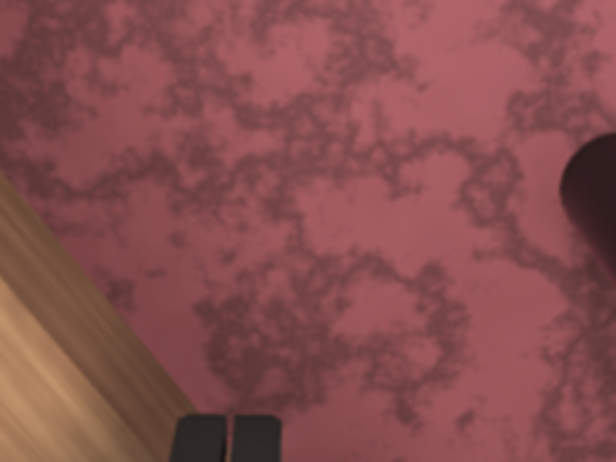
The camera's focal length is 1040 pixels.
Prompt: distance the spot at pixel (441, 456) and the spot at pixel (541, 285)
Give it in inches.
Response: 6.9

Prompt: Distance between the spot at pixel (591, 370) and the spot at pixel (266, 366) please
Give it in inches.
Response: 10.7

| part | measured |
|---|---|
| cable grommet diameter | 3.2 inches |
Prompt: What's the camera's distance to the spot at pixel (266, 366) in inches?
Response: 34.4

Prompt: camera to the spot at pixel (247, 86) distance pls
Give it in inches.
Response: 31

